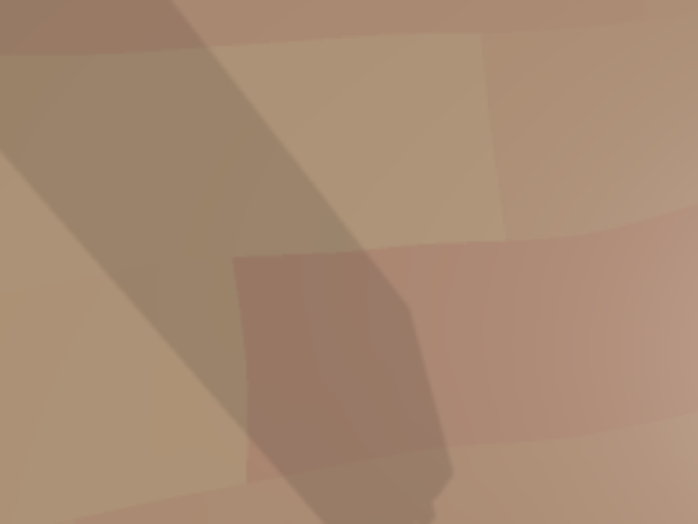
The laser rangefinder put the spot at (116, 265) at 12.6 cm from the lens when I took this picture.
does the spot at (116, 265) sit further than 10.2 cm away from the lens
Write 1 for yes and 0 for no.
1
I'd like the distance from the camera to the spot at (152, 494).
12.7 cm
